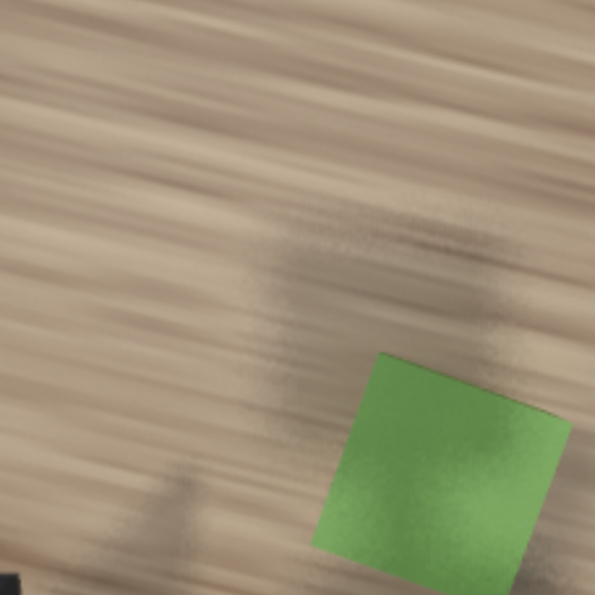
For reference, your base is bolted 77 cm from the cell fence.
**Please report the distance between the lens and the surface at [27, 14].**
~23.2 cm.

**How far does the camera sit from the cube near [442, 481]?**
~18 cm.

